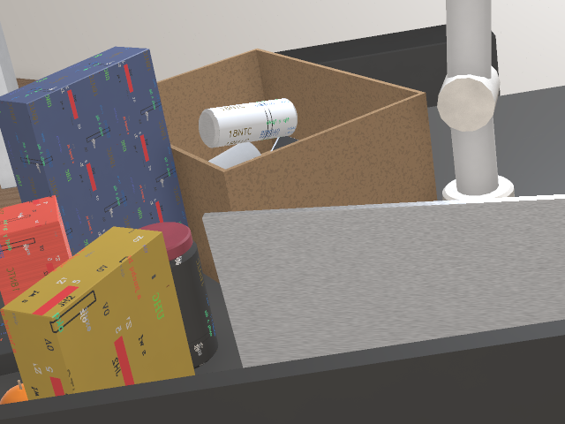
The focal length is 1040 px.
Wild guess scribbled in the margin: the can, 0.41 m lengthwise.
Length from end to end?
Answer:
0.14 m
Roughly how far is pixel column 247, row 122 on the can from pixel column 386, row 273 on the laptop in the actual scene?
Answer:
0.535 m
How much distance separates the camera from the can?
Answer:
1.412 m
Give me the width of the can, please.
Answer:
0.052 m
